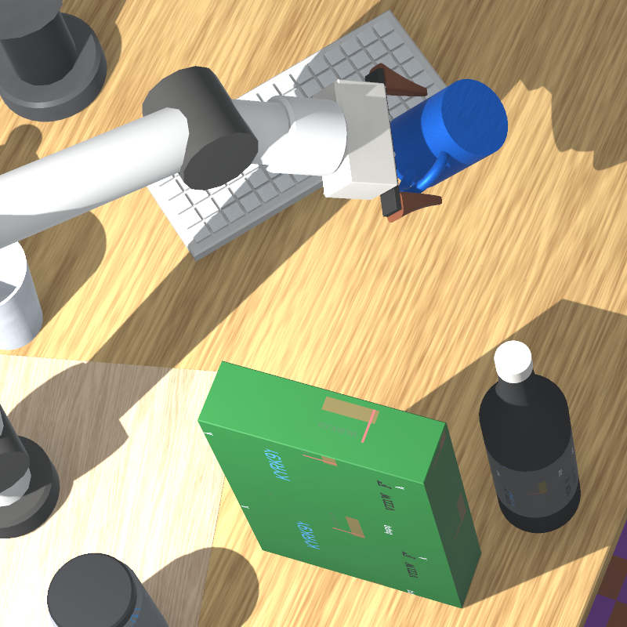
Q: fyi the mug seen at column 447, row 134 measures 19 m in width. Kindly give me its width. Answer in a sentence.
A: Roughly 0.07 m. The 19 m figure must have the wrong number or unit.
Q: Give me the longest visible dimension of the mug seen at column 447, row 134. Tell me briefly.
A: 0.11 m, roughly.
